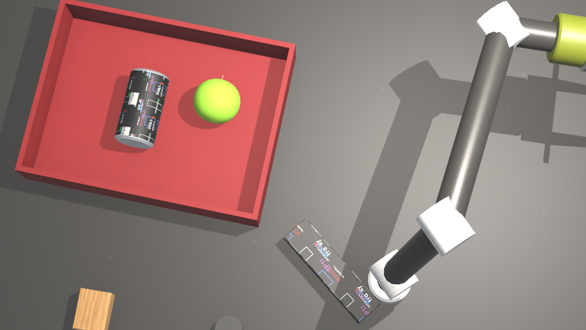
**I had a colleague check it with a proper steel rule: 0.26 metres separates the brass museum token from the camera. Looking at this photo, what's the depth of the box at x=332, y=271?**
It's roughly 1.8 metres from the lens.

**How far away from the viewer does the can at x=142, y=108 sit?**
Around 1.83 metres.

